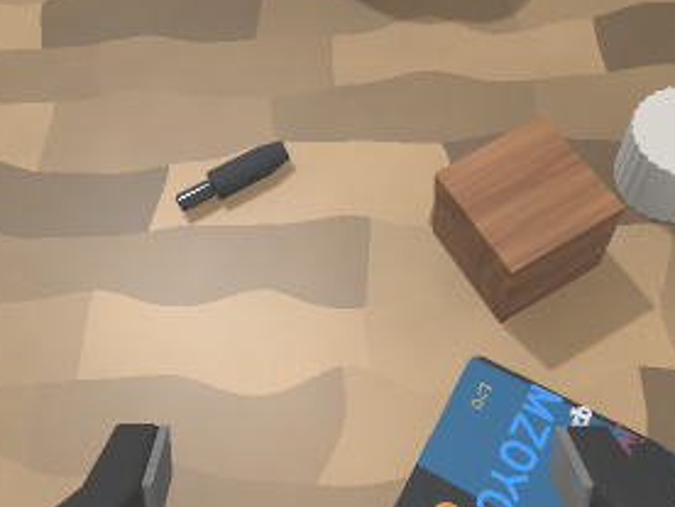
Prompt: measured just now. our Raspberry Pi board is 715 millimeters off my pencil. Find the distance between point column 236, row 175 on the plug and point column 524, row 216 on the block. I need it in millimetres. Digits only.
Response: 82

